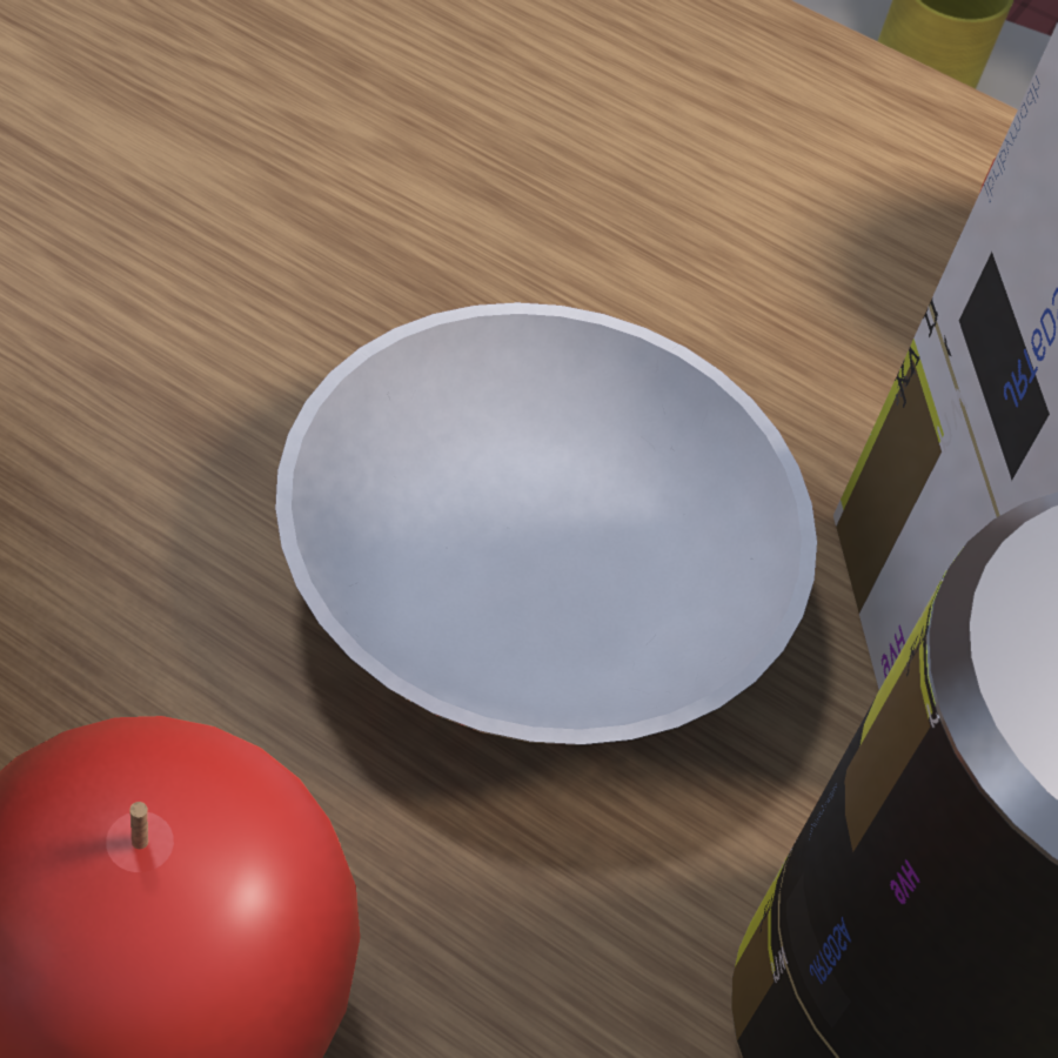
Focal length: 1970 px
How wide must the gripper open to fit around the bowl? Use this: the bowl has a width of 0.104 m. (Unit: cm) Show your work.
True size ≈ 10.4 cm (from the question)
So the width is 10.4 cm.
